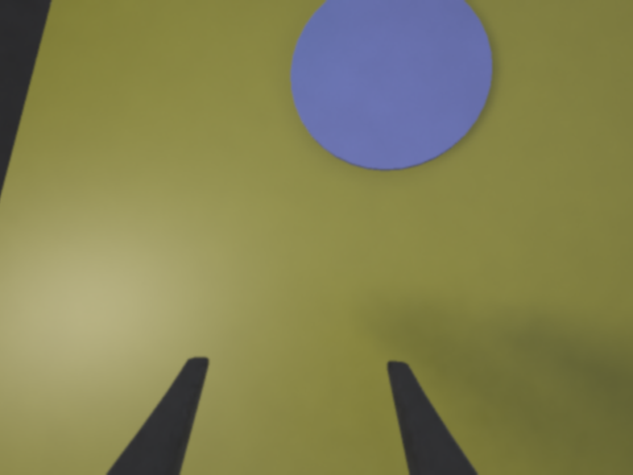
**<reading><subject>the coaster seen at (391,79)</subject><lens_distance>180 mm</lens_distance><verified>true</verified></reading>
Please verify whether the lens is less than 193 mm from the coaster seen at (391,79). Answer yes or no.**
Yes.

